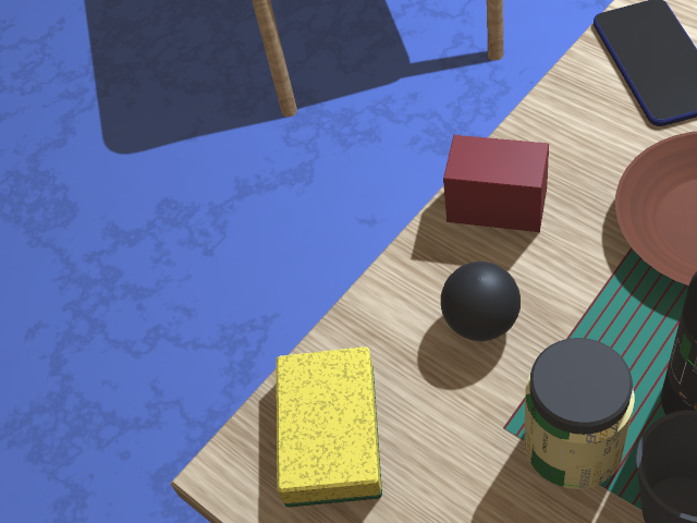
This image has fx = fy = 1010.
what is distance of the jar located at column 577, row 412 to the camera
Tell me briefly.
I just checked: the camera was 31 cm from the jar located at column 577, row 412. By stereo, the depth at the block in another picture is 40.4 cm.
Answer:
Using the given value, 31 cm.
